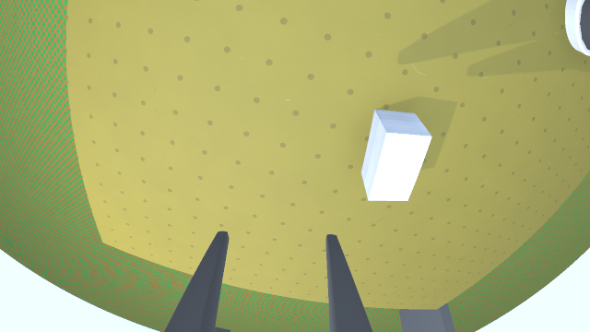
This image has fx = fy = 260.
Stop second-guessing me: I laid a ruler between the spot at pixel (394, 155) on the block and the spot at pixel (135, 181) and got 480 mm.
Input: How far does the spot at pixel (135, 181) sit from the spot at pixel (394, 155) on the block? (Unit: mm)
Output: 480 mm
